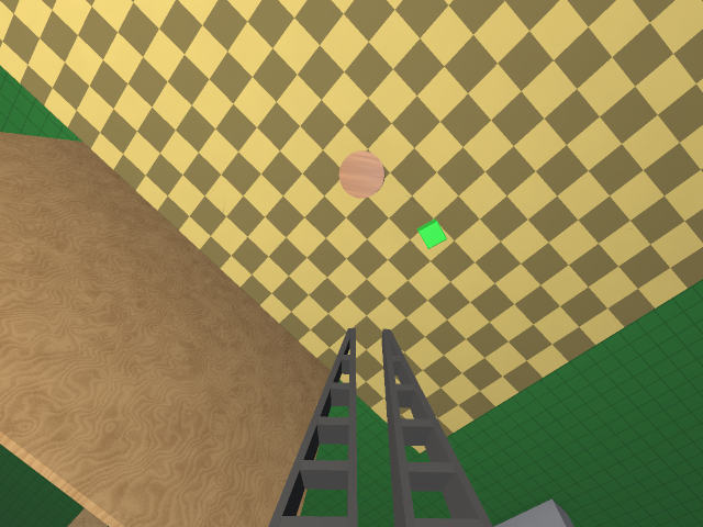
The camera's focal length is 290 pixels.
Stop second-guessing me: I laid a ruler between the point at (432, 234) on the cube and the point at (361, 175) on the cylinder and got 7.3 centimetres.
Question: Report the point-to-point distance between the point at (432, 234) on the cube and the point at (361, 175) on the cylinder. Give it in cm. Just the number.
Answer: 7.3

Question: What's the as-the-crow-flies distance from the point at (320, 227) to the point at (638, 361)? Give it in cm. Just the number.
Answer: 95.4

